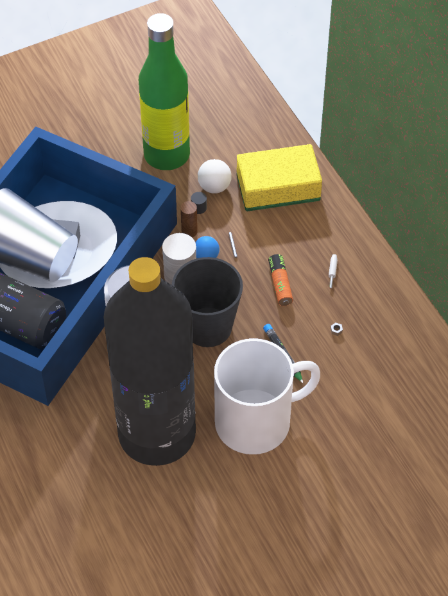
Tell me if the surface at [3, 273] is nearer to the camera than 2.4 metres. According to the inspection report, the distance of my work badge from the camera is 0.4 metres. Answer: Yes.
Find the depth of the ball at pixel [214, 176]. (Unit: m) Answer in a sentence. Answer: I'd estimate 1.78 metres.
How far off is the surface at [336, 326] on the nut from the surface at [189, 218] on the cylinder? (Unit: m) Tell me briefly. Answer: Roughly 0.22 metres in a straight line.
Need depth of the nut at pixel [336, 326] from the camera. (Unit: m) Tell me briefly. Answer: Somewhere near 1.69 metres.
